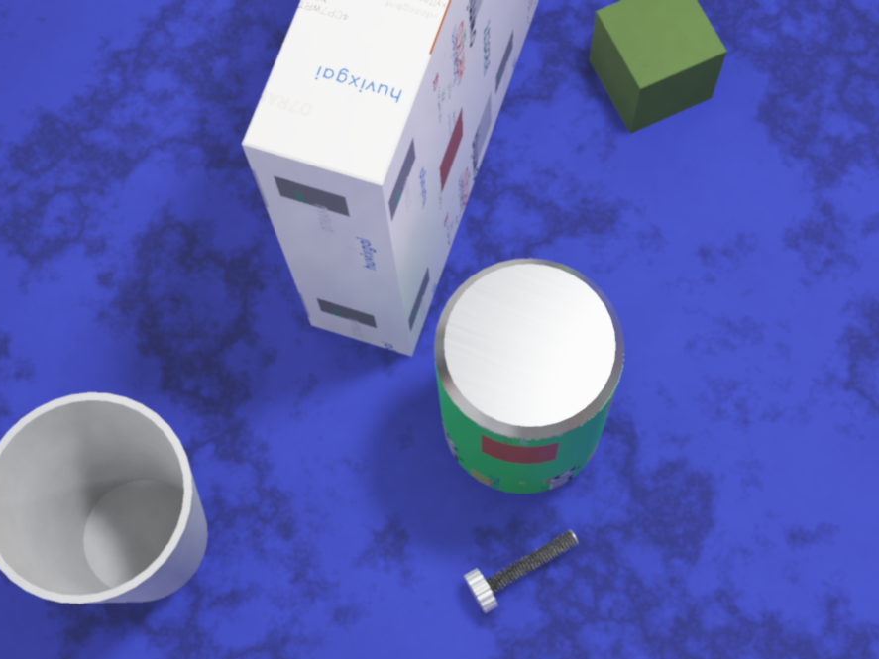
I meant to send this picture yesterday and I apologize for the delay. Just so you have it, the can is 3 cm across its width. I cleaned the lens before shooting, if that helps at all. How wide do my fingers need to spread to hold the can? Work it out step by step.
Actual size = 3.0 cm (as stated)
Answer: 3.0 cm
